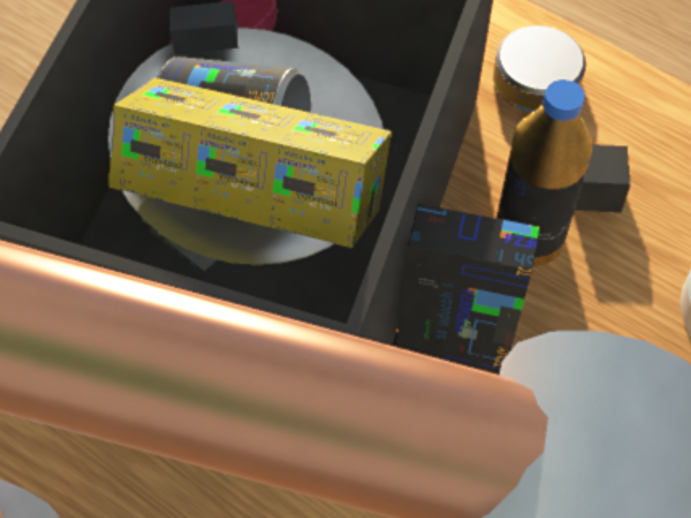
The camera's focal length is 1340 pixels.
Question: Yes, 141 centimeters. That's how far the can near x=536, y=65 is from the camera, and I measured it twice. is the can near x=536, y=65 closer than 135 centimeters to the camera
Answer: no

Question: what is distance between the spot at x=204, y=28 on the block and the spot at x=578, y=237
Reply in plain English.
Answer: Straight-line distance, the spot at x=204, y=28 on the block to the spot at x=578, y=237: 42.4 centimeters.

